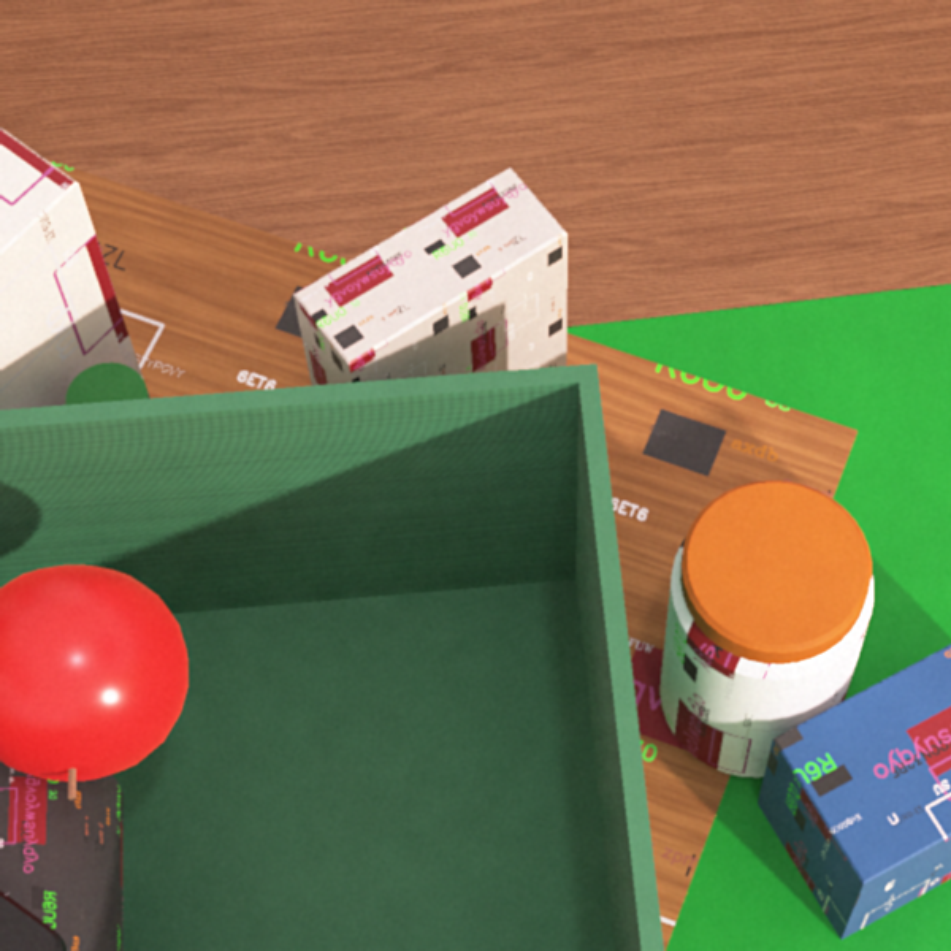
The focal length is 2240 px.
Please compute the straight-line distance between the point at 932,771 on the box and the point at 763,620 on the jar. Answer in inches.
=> 3.7 inches
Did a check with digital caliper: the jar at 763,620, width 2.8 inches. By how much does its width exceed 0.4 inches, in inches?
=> 2.4 inches
